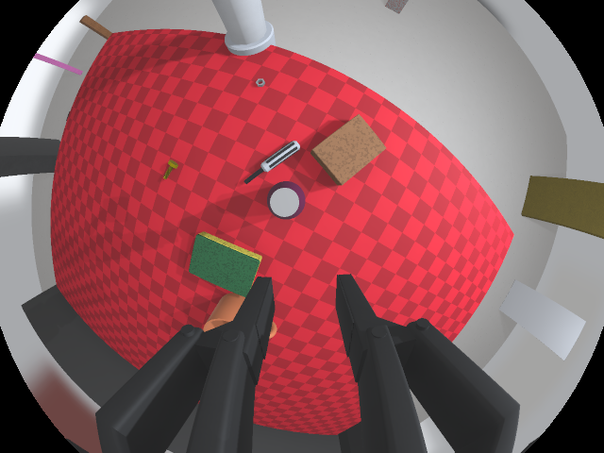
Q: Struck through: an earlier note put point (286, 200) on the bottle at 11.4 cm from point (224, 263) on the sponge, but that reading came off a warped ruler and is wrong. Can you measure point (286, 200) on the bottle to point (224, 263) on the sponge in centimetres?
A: 16.3 cm
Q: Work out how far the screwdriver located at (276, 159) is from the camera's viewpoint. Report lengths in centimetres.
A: 27.2 cm
